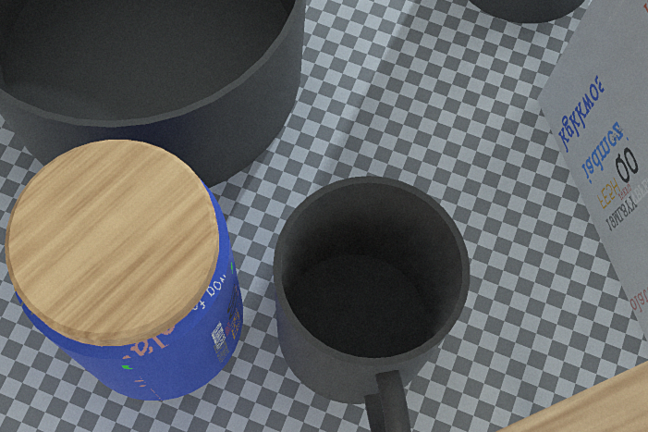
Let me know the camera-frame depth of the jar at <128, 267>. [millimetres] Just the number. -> 316
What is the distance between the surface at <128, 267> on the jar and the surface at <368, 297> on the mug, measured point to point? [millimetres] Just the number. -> 160
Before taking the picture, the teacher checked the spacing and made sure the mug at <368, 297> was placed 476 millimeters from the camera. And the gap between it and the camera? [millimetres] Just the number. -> 476
